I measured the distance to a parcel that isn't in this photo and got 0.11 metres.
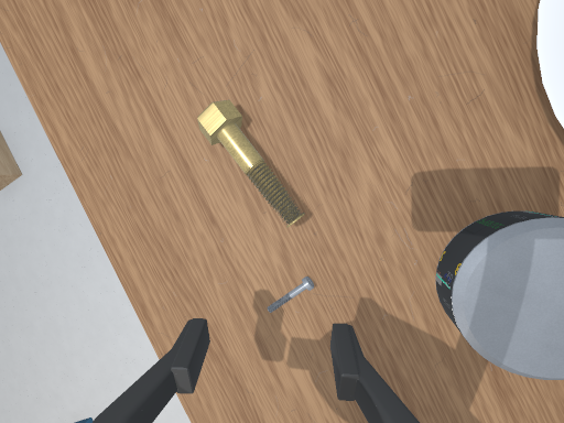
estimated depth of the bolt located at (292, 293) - 0.189 metres
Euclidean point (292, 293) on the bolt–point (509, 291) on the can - 0.121 metres
